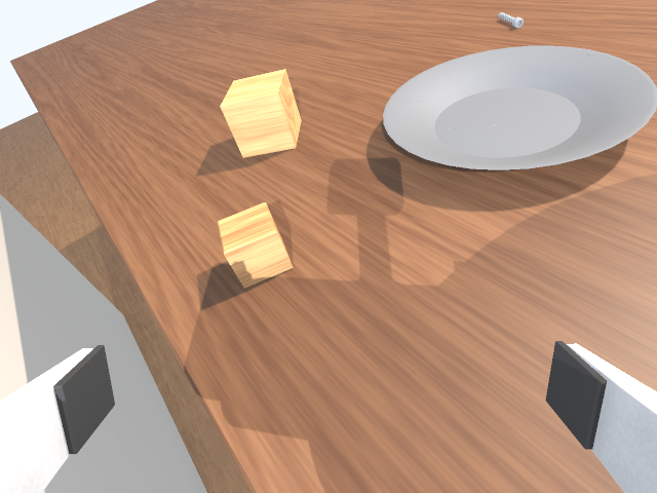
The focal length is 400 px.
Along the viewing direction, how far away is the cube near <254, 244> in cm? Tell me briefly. Depth: 22.2 centimetres.
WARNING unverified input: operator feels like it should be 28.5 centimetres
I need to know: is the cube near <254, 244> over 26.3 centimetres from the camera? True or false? false
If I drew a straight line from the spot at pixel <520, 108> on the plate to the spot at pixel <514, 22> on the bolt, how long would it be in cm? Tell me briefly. The distance is about 17.4 centimetres.
